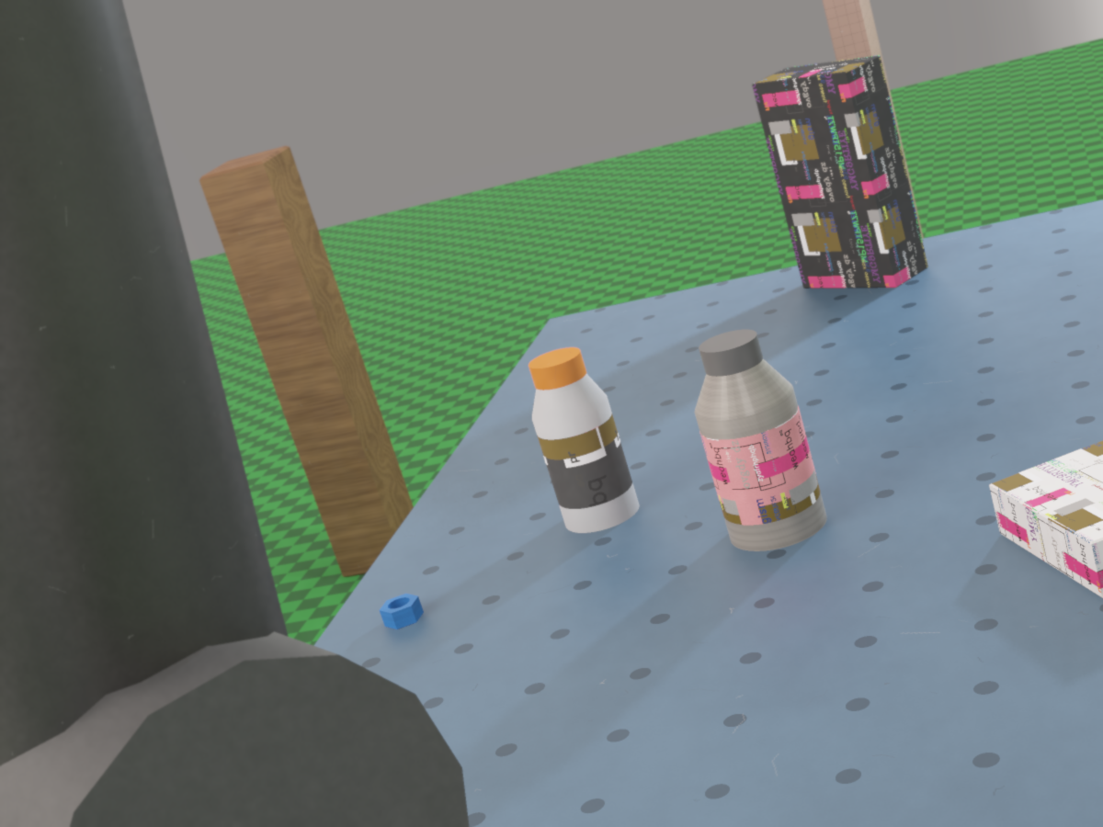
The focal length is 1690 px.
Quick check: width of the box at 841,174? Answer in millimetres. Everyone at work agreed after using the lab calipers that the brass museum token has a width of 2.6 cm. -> 94 millimeters
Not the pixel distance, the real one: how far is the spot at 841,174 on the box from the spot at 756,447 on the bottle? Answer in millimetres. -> 420 millimeters
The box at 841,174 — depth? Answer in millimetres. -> 1198 millimeters
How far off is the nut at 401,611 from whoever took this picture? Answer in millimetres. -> 895 millimeters
